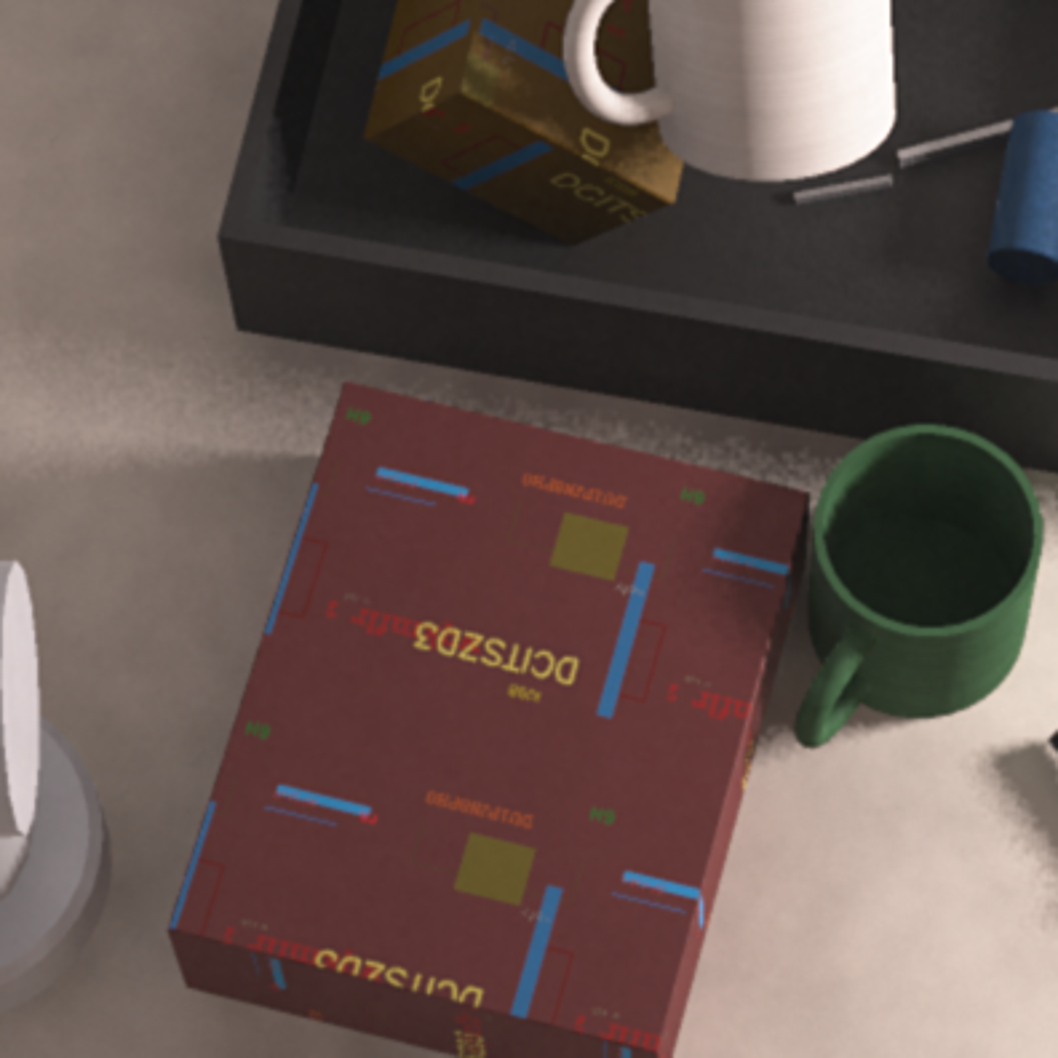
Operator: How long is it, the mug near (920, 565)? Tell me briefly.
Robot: About 0.1m, I think.
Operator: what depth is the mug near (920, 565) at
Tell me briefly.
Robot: About 1.54m from the camera.
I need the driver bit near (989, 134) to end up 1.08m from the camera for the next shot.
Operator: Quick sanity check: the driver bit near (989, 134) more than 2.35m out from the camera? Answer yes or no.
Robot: No.
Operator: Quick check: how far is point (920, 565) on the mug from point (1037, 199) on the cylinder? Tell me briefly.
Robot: Somewhere around 0.14m.
